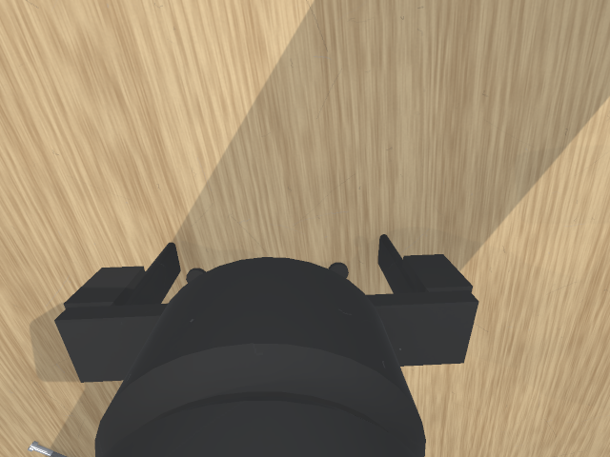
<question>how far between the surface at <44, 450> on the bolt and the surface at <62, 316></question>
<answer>6.7 inches</answer>
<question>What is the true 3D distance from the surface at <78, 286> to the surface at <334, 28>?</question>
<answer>5.7 inches</answer>
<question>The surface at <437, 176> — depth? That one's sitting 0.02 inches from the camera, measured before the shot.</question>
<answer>About 4.9 inches, going by the photo. Is 0.02 inches a typo?</answer>
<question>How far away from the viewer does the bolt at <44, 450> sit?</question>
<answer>7.1 inches</answer>
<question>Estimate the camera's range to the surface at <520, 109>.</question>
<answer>4.5 inches</answer>
